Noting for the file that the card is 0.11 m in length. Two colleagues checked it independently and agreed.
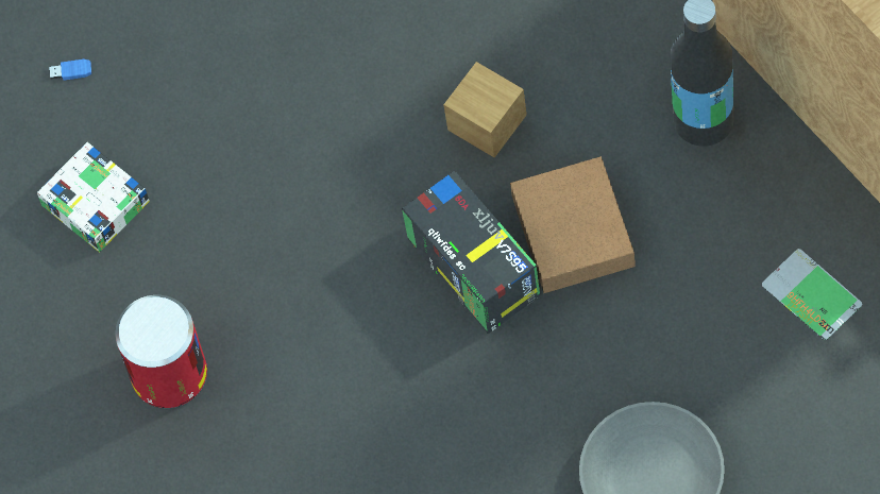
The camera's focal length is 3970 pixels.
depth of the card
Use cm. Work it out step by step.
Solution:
Real size = 11.0 cm, as given
Endpoints: (780, 266), (844, 322)
Size in pixels = √((844 − 780)² + (322 − 266)²) = 85 px
Distance = focal length × real size ÷ size in pixels = 3970 × 11.0 ÷ 85 = 513.8 cm
